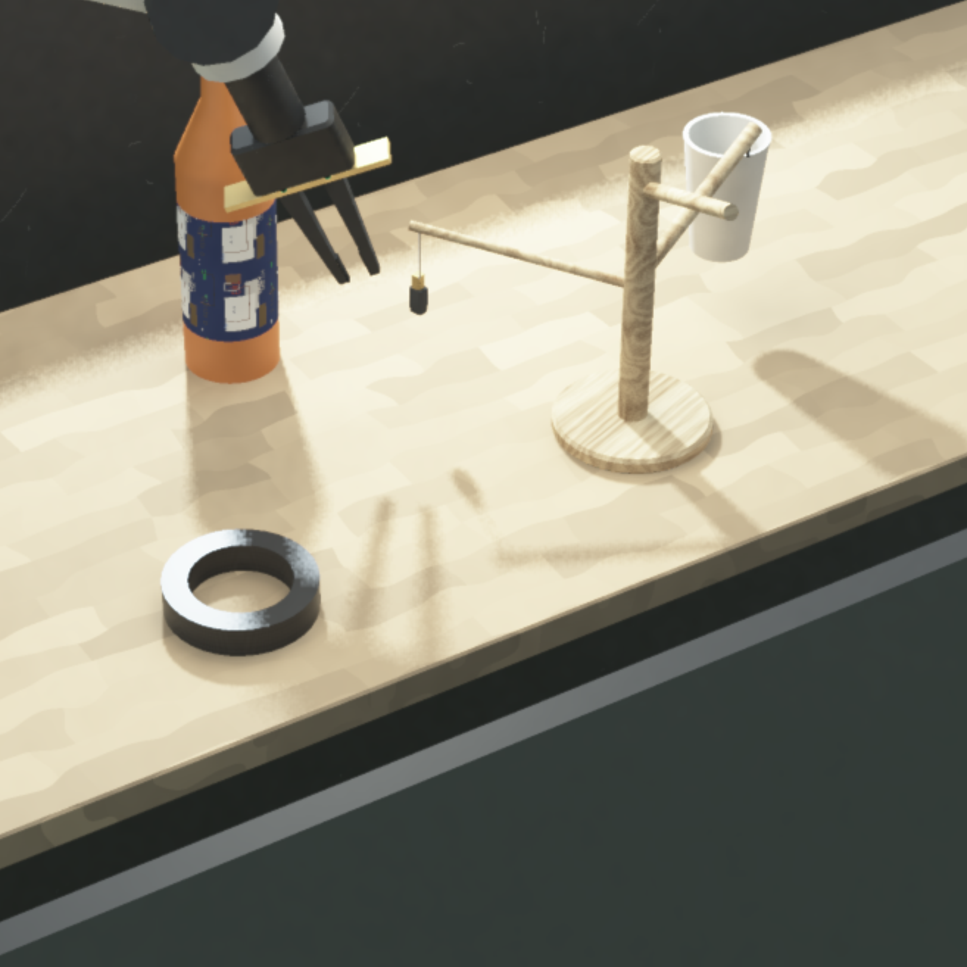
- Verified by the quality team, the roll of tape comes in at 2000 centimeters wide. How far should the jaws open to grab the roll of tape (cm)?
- About 11 centimeters, going by the photo. Is 2000 centimeters a typo?
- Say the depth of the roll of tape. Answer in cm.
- It's roughly 214 centimeters from the lens.
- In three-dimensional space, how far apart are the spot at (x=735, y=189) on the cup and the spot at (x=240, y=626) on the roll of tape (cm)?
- ~54 centimeters
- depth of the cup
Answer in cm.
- 236 centimeters from the camera.
